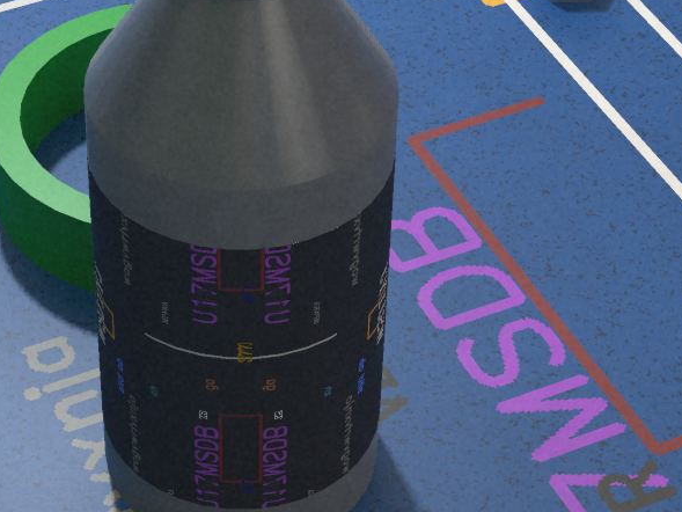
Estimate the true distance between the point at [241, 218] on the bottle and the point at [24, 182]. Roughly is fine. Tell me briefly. About 14 centimetres.
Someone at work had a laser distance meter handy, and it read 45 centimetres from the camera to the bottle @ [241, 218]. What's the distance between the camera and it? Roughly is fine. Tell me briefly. It's 45 centimetres, as stated.
